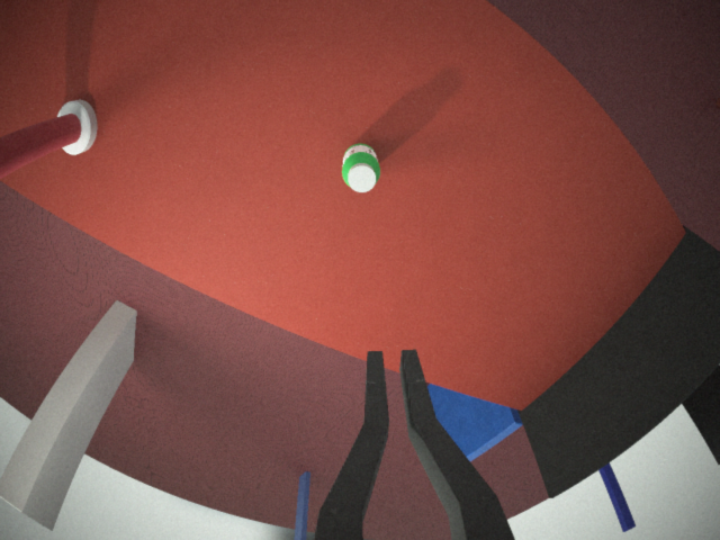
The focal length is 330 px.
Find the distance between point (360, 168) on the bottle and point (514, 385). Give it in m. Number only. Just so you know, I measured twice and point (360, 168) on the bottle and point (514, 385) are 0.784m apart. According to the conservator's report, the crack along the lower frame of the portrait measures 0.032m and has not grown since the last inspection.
0.784
